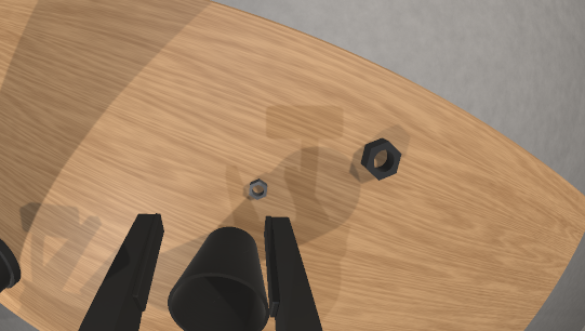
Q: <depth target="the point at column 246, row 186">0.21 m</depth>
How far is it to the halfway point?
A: 0.105 m
